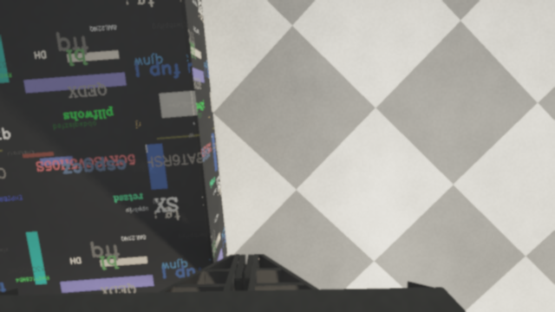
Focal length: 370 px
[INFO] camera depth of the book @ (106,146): 11.1 cm
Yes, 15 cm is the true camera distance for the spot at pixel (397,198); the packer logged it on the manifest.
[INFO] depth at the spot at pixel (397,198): 15 cm
